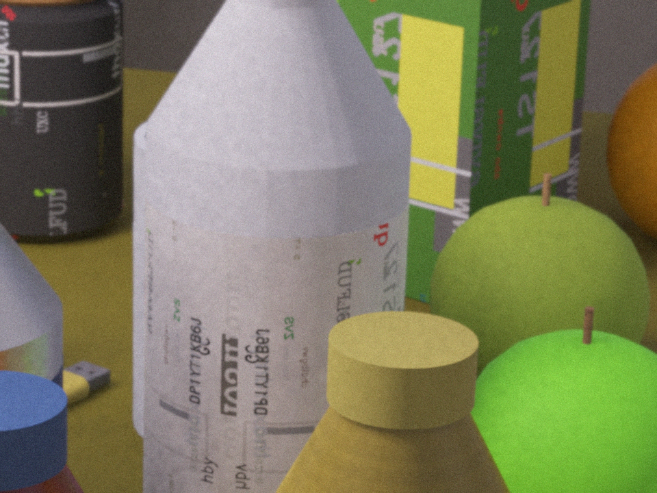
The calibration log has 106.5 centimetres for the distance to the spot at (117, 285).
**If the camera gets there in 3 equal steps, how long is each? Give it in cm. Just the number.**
35.5

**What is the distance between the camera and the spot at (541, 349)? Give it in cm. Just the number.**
80.4

